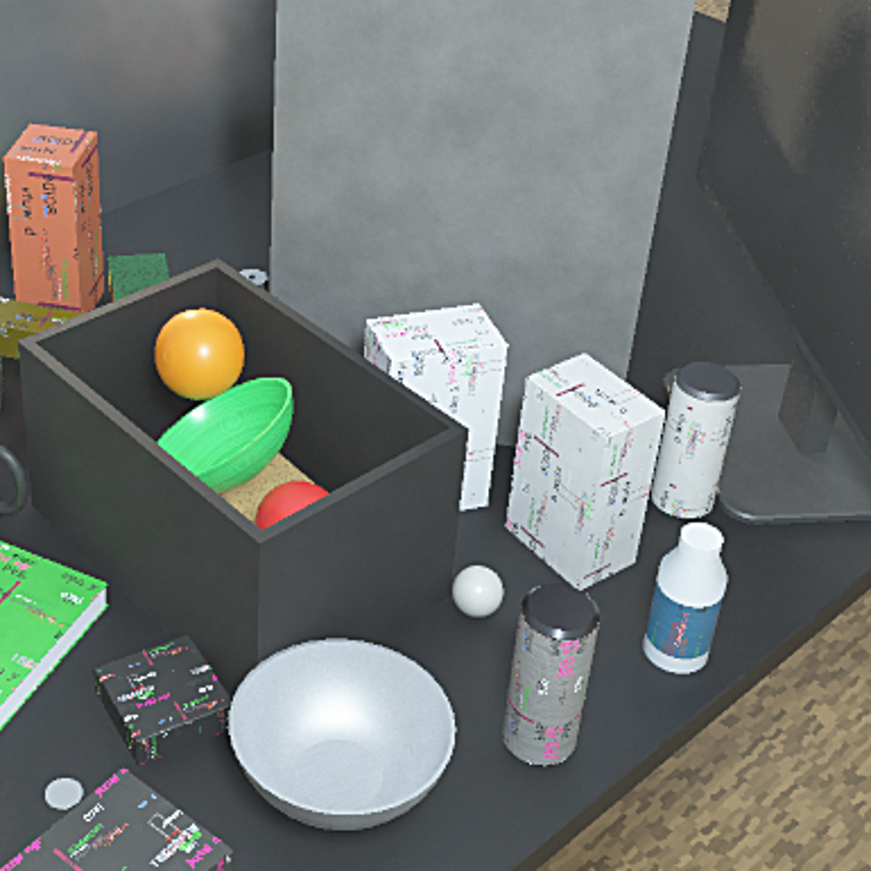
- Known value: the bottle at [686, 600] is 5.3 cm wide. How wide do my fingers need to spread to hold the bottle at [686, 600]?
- 5.3 cm
